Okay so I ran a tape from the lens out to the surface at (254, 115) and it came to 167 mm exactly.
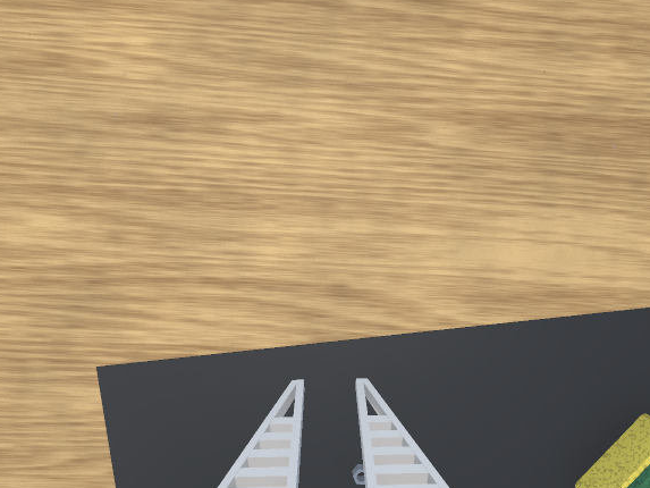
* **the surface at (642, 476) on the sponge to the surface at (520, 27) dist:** 211 mm.
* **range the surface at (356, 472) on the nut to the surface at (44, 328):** 164 mm.
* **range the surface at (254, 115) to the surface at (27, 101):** 101 mm.
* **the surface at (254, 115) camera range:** 167 mm.
